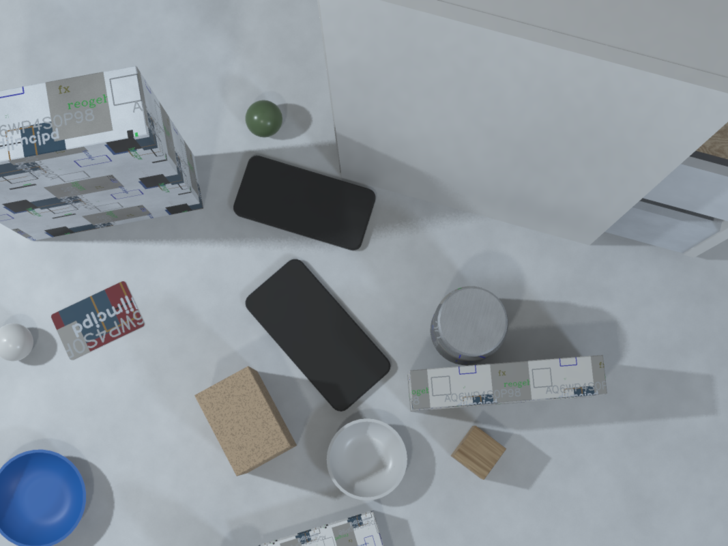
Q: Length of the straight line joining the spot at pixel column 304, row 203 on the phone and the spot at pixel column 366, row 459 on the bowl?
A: Estimated: 27.9 centimetres.
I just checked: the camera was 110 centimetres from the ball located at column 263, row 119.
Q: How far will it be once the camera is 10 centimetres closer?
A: Going by the figure you gave, it's 100 centimetres.
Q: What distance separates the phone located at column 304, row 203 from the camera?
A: The depth is 111.7 centimetres.
